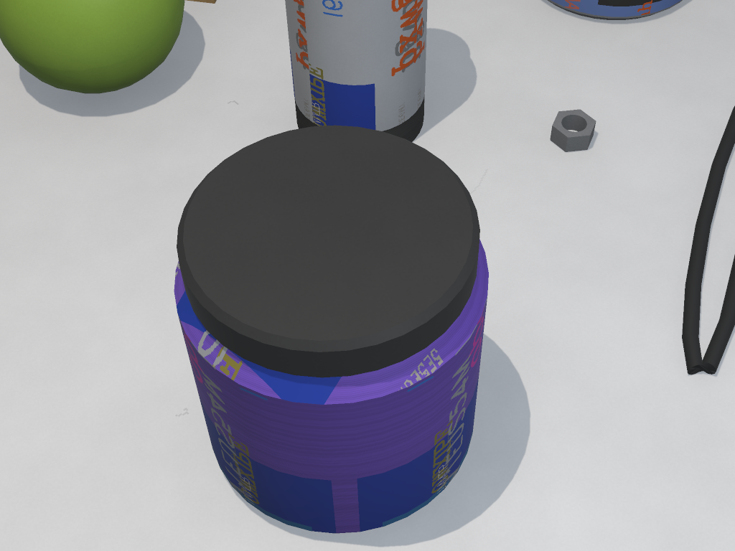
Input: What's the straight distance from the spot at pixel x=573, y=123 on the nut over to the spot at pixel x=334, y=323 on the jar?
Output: 8.7 inches.
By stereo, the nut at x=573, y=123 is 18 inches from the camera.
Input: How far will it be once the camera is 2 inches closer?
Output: 16 inches.
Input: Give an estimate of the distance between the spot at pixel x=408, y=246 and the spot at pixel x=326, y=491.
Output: 3.2 inches.
